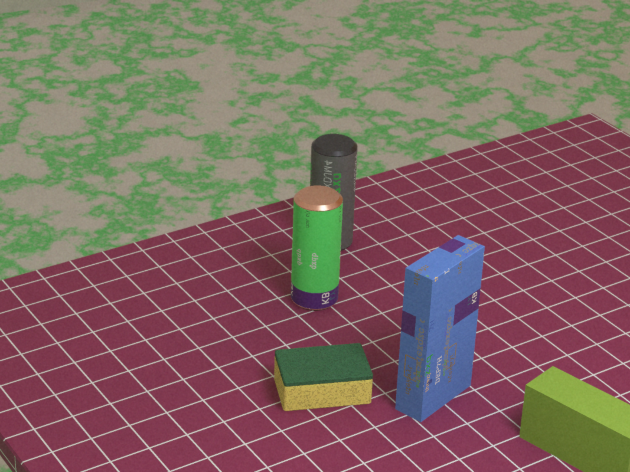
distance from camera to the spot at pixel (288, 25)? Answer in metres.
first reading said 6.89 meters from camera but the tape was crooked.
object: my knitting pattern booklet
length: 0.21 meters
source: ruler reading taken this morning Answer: 4.08
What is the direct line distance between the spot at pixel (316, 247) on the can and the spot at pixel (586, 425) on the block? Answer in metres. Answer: 0.37
